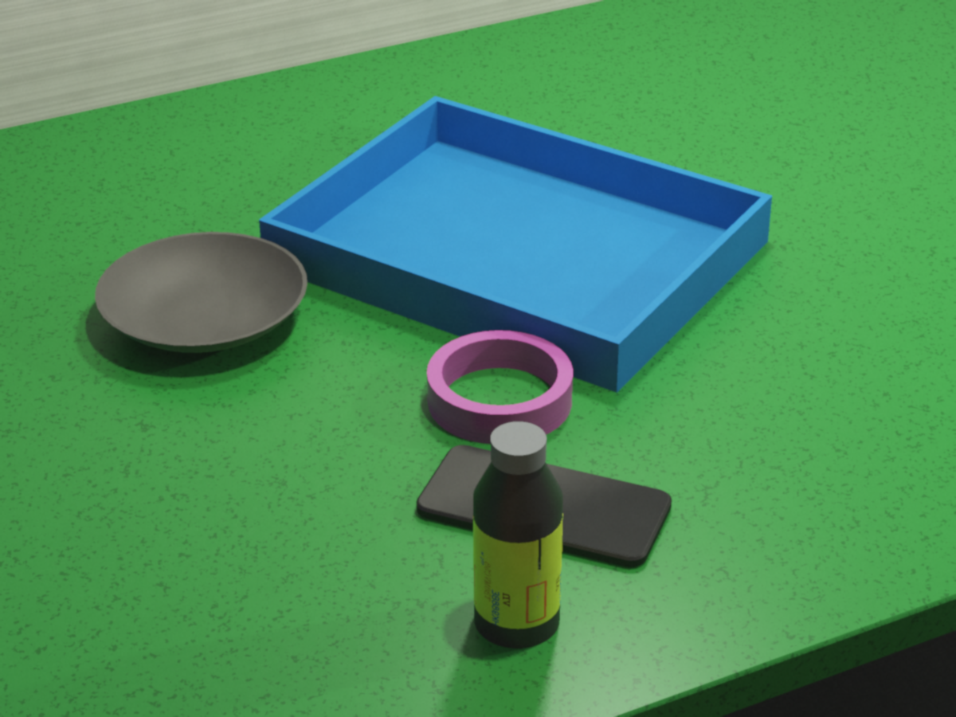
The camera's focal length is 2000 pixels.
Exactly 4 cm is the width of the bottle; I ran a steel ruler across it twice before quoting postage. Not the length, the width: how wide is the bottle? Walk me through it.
True span ≈ 4.0 cm (as stated)
There's nothing to calculate: the width is 4.0 cm.
